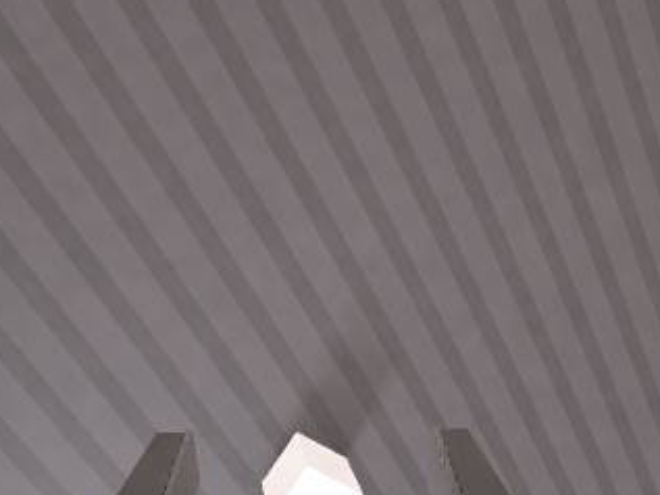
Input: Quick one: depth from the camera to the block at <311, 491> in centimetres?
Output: 18.9 cm
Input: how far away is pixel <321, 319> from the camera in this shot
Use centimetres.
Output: 21.3 cm
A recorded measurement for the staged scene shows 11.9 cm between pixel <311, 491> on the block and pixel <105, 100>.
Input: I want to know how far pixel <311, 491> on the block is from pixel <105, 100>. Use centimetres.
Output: 11.9 cm
